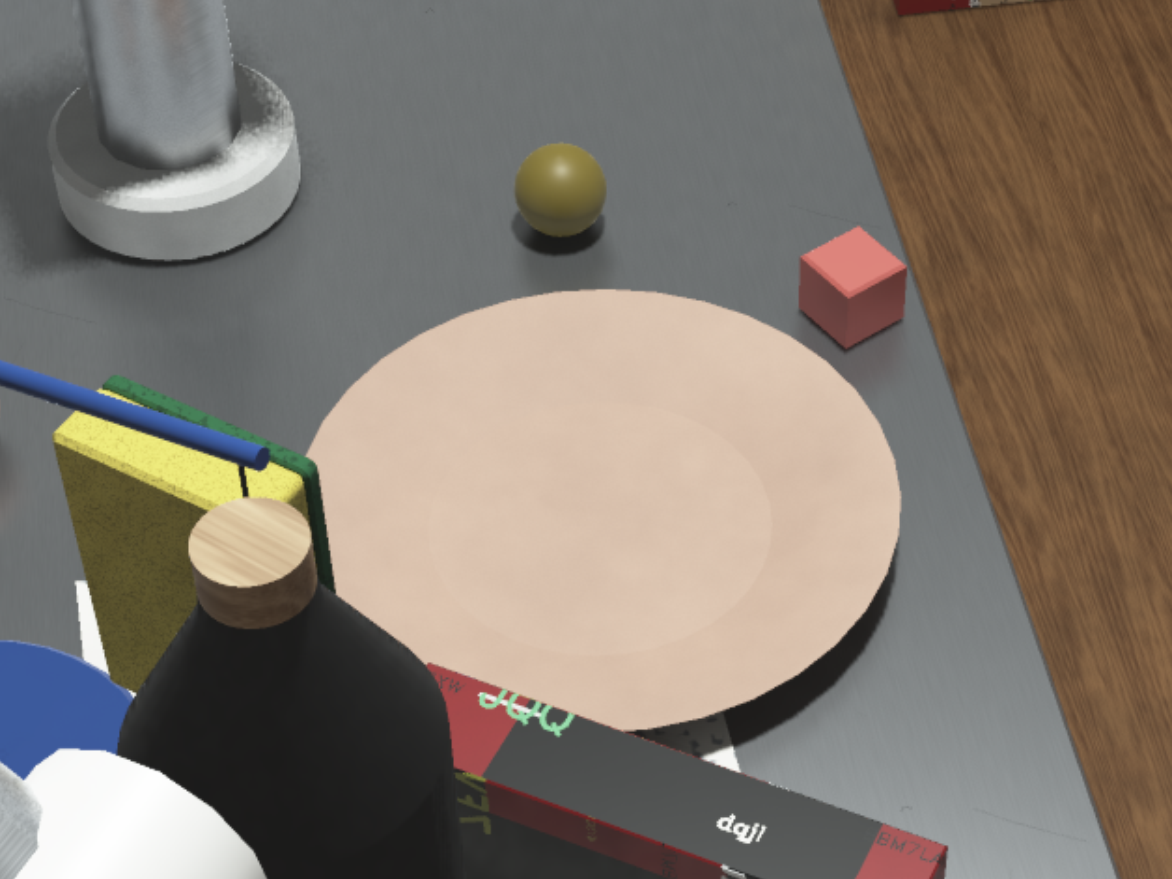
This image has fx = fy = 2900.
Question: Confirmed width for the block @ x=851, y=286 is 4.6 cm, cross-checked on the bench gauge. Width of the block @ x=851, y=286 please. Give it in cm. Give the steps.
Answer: True span = 4.6 cm (from the question)
Answer: 4.6 cm
